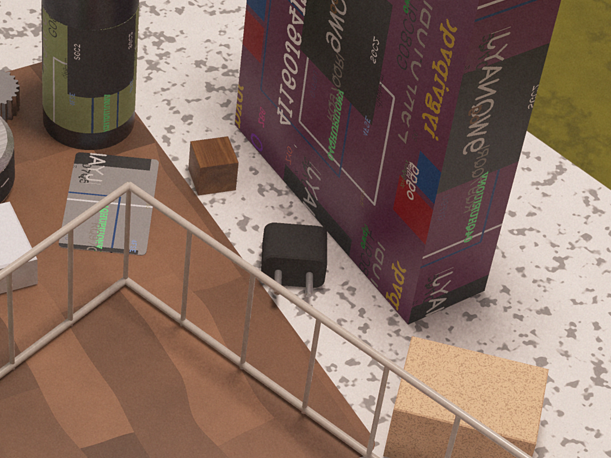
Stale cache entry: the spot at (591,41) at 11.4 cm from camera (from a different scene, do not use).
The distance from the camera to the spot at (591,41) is 237.1 cm.
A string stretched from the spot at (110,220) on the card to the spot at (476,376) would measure 26.1 cm.
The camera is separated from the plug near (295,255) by 101.6 cm.
